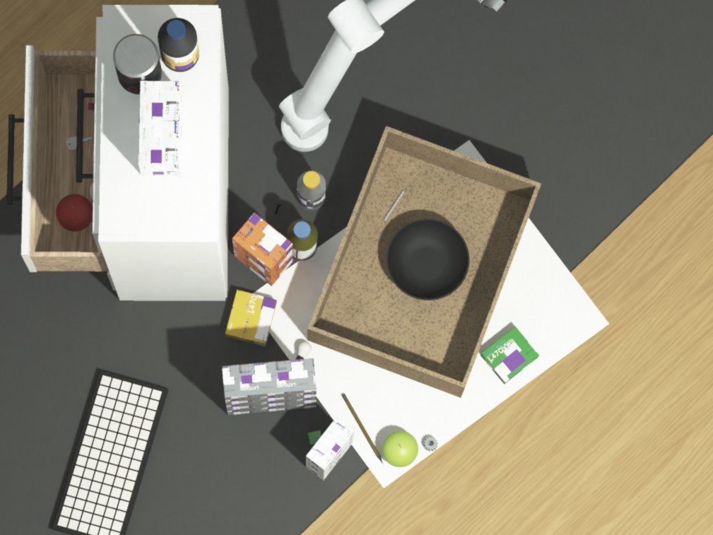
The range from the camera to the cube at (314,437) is 4.65 m.
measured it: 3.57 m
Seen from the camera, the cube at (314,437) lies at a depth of 3.57 m.
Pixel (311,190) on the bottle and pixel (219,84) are 0.33 m apart.
